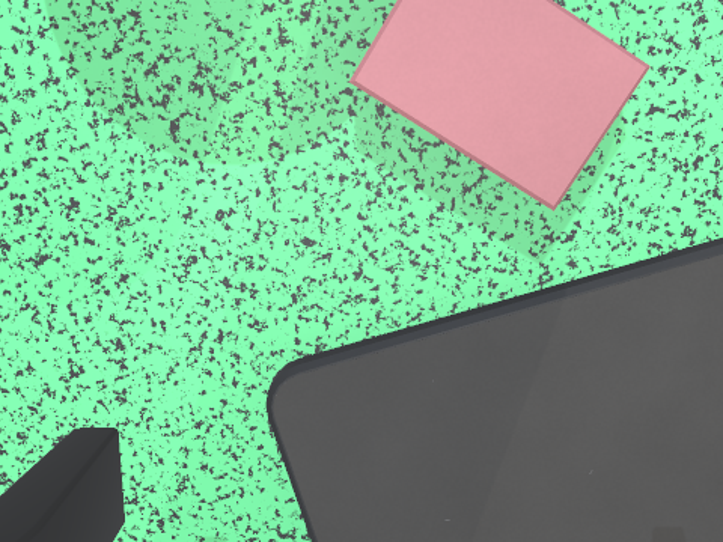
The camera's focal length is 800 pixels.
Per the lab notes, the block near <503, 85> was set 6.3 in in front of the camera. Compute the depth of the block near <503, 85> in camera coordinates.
I'll go with the given 6.3 in.
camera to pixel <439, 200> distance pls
The camera is 7.5 in from pixel <439, 200>.
